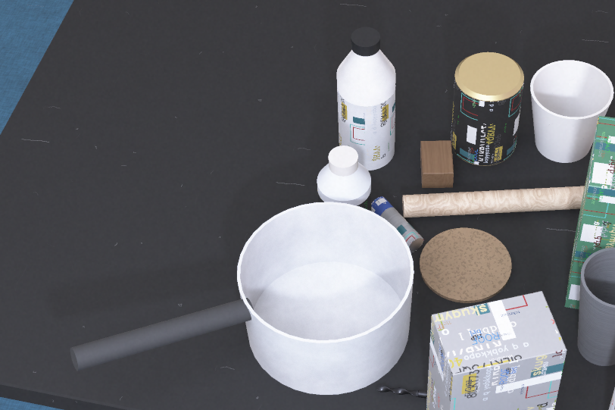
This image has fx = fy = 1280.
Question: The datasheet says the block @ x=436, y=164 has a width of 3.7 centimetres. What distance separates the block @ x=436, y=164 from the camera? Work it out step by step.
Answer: Actual size = 3.7 cm (given)
Edge pixels: (421, 164), (452, 164)
Size in pixels = 452 - 421 = 31 px
Distance = focal length × actual size / size in pixels = 1280 × 3.7 / 31 = 152.8 cm
